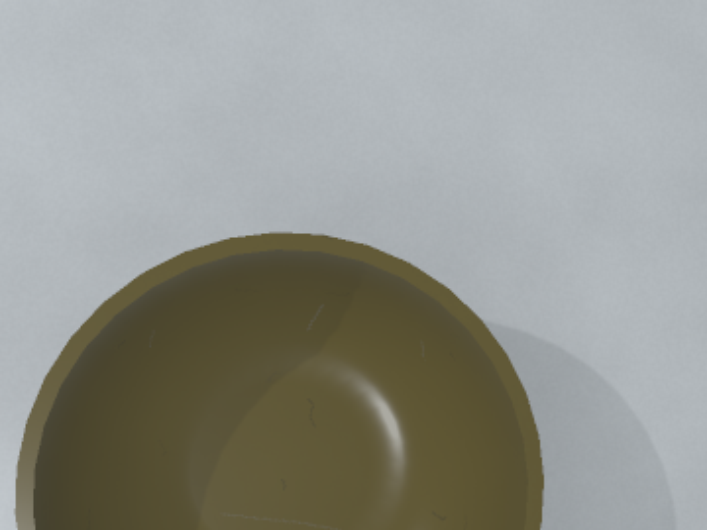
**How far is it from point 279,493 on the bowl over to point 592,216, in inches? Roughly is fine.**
around 3in

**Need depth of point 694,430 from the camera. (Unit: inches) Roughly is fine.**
around 10in

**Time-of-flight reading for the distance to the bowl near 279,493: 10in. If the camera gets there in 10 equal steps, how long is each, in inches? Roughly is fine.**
1in

